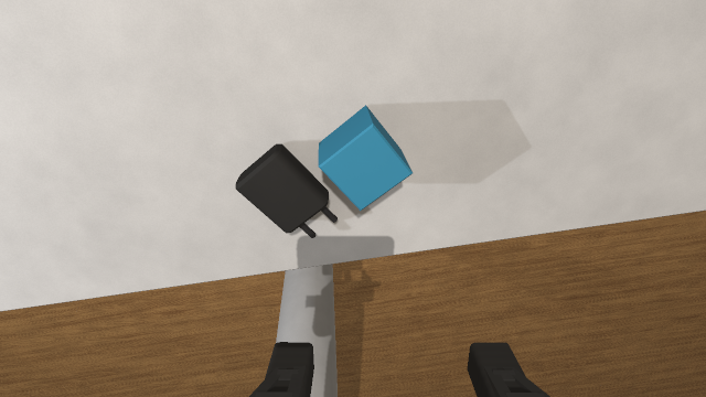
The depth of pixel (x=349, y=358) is 1435 mm.
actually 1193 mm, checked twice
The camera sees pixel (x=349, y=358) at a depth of 1193 mm.
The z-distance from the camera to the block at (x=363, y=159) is 165 mm.
